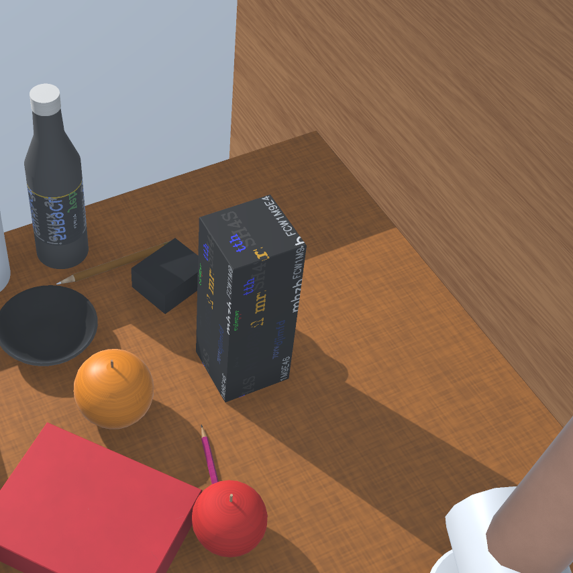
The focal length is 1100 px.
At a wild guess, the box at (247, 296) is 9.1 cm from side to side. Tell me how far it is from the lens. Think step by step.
Real size: about 10.3 cm
Opposite edges: (197, 297), (299, 299)
Size in pixels = sqrt((299 - 197)^2 + (299 - 297)^2) = 102 px
Distance = focal length * real size / size in pixels = 1100 * 10.3 / 102 = 111.1 cm
